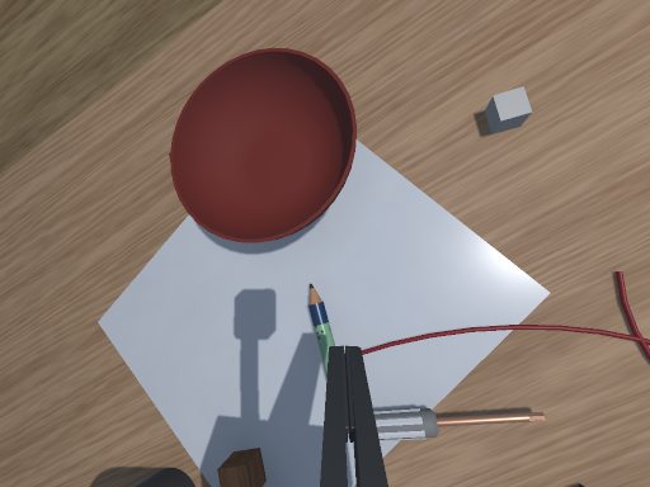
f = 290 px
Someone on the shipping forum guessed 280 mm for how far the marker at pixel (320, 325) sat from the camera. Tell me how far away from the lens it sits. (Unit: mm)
236 mm.
